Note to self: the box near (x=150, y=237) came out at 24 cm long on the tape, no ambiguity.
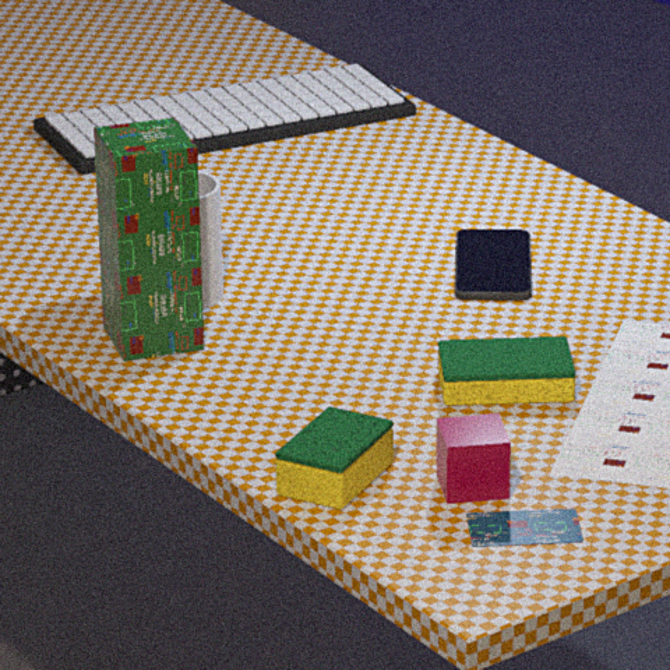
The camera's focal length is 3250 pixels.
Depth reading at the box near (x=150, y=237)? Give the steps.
True span = 24.0 cm (as stated)
Edge pixels: (144, 121), (155, 356)
Span in pixels = √((155 - 144)² + (356 - 121)²) = 235 px
Distance = focal length · true span / span in pixels = 3250 · 24.0 / 235 = 331.9 cm
